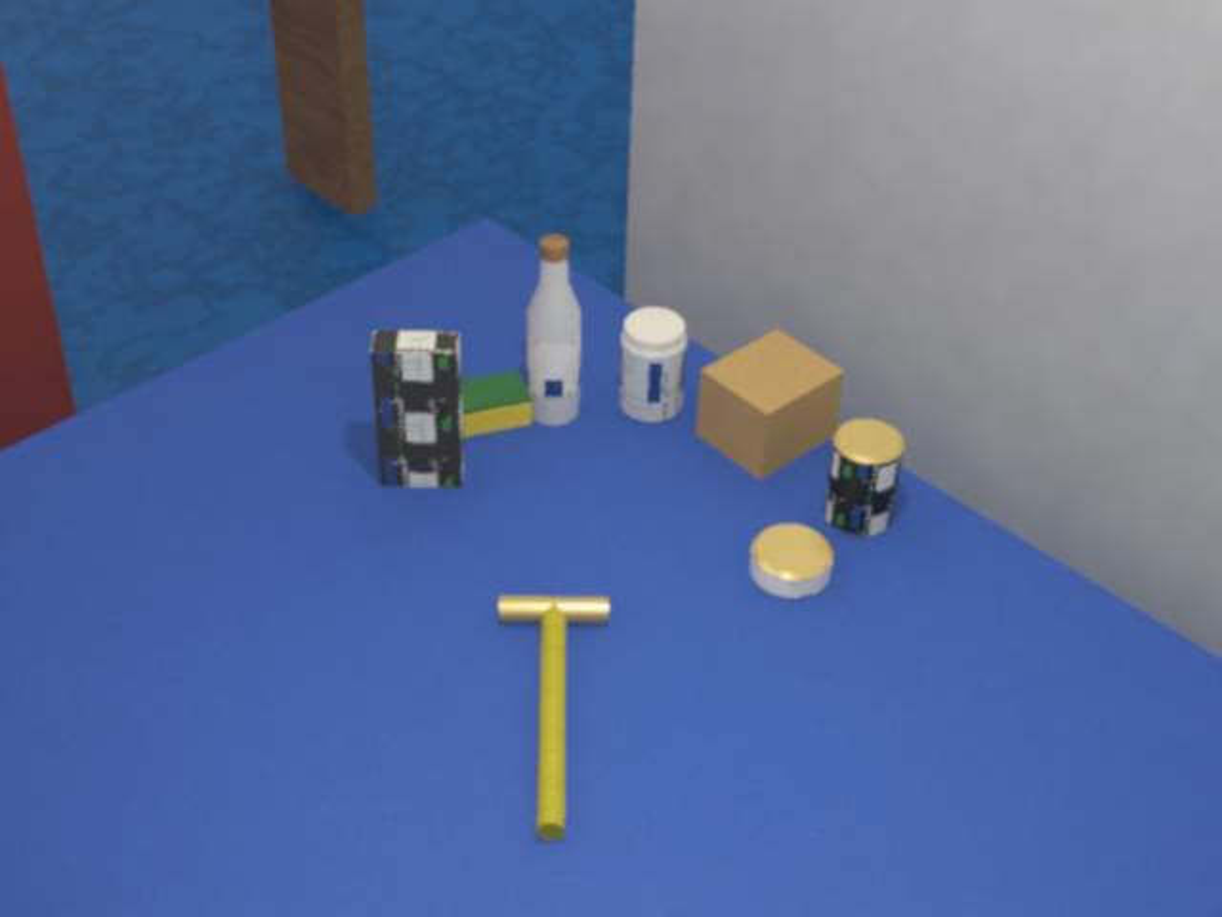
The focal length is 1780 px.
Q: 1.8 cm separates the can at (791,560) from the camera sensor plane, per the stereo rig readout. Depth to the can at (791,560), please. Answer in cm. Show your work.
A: 1.8 cm can't be right, so I'll go by the picture.
Real size ≈ 8.3 cm
Edge pixels: (751, 560), (831, 560)
Size in pixels = 831 - 751 = 80 px
Depth = focal length × real size / size in pixels = 1780 × 8.3 / 80 = 184.7 cm
